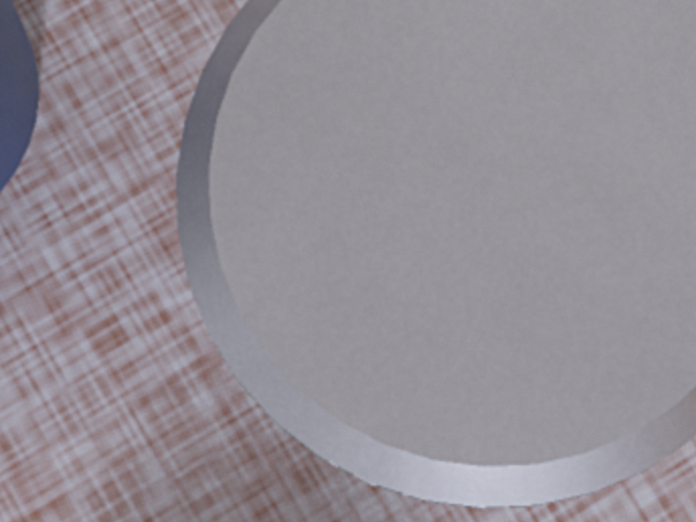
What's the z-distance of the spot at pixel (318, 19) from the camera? Seen from the camera, the spot at pixel (318, 19) lies at a depth of 14.5 centimetres.
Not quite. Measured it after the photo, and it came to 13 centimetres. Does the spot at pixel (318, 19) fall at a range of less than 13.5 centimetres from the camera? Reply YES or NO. YES
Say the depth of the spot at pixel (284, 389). In camera coordinates, the spot at pixel (284, 389) has a depth of 12.6 centimetres.
